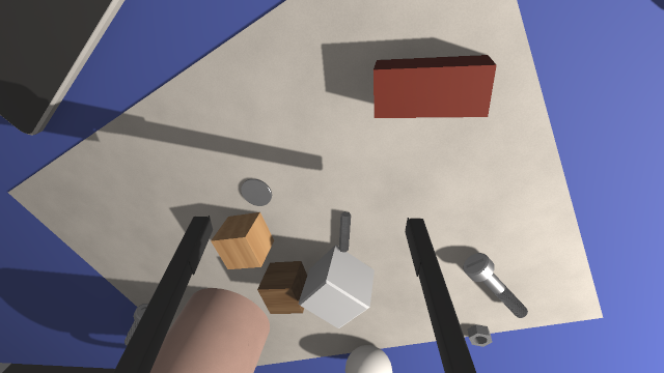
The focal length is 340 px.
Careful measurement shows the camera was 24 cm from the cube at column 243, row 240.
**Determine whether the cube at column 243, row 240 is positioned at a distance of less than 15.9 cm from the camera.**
Nope

